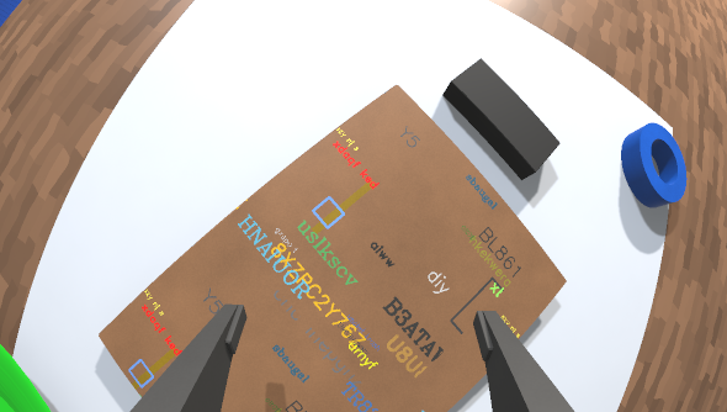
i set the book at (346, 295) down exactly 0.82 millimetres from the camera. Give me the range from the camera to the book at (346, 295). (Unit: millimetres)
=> I think there's been a mix-up: it looks like 150 millimetres, not 0.82 millimetres.
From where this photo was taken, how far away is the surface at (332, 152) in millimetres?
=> Approx. 162 millimetres
